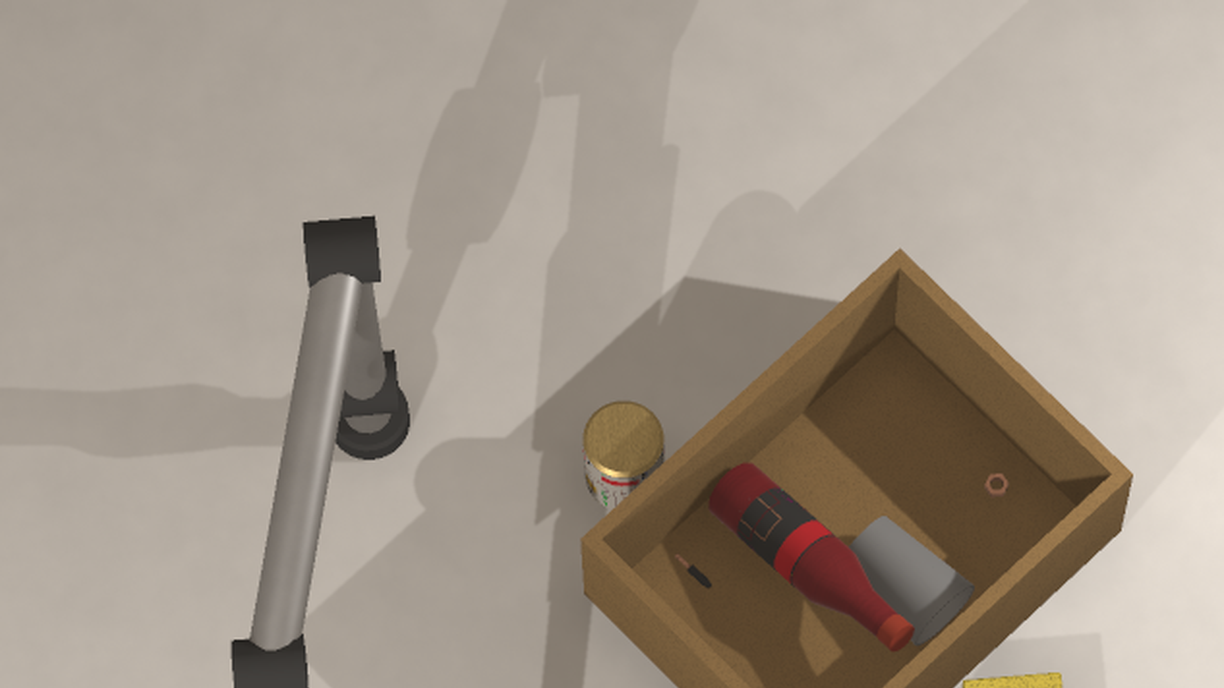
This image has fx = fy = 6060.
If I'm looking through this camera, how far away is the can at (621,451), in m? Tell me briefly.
Estimated at 5.51 m.

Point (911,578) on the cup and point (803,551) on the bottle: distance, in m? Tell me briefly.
About 0.1 m, straight-line.

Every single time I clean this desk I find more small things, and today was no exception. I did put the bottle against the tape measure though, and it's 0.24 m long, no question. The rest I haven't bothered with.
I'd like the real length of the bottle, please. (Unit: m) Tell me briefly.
0.24 m end to end.

